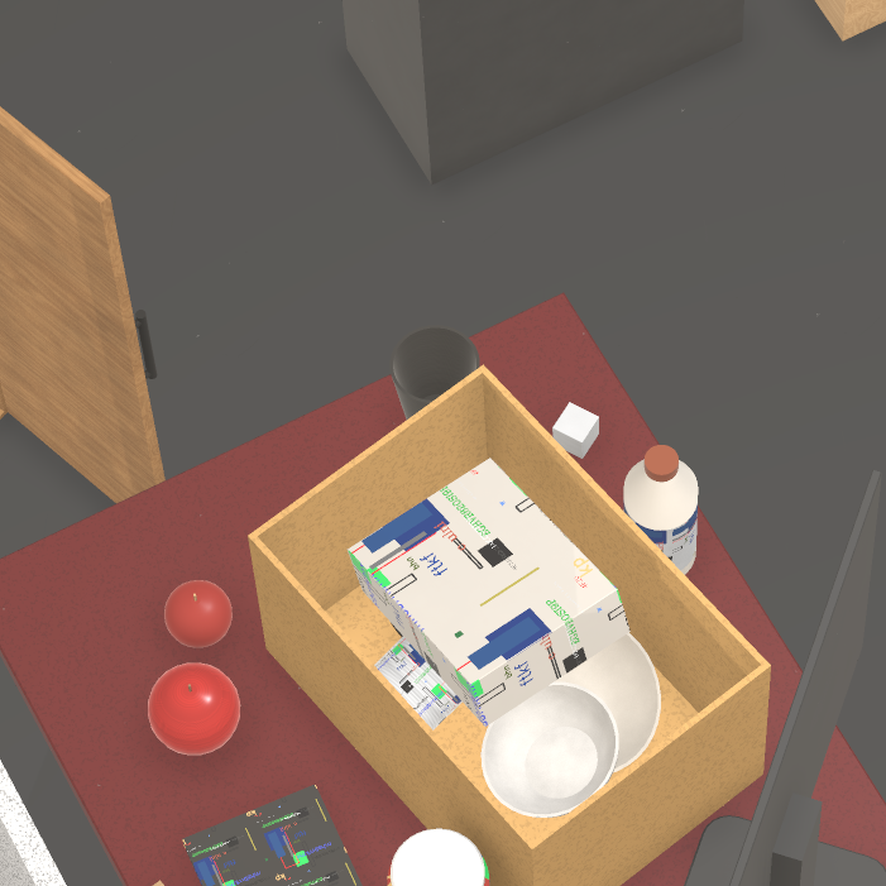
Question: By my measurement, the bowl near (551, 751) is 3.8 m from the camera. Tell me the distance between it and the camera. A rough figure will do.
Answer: The camera is 3.8 m from the bowl near (551, 751).

